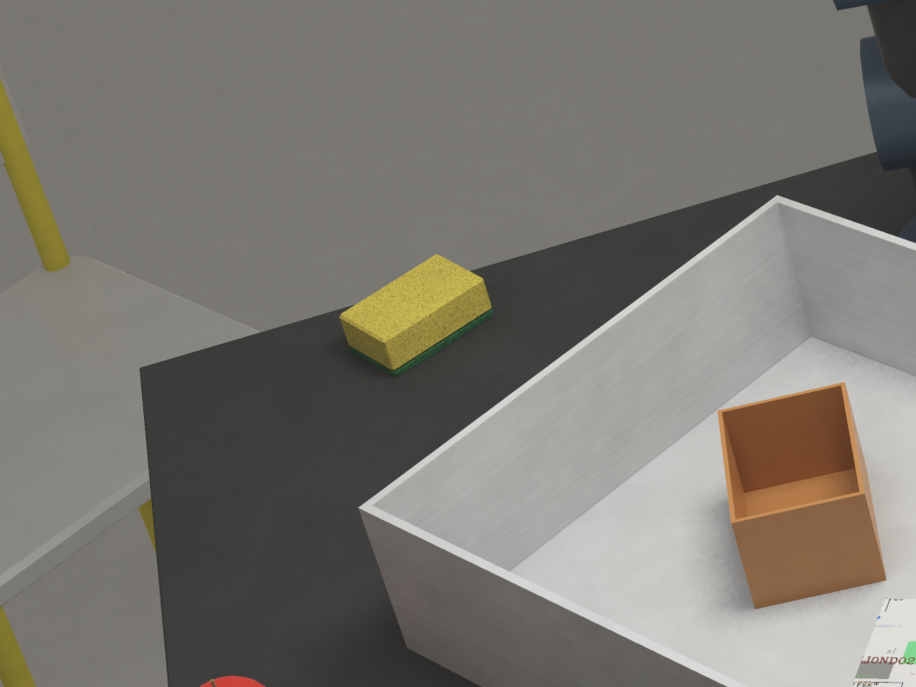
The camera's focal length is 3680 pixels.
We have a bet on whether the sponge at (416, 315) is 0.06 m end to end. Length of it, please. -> Along its longest axis, the sponge at (416, 315) measures 0.11 m.
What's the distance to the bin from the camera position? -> The camera is separated from the bin by 2.5 m.
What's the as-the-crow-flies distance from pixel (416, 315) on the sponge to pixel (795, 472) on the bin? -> From pixel (416, 315) on the sponge to pixel (795, 472) on the bin it is 0.37 m.
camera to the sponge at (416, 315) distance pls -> The sponge at (416, 315) sits 2.73 m from the camera.
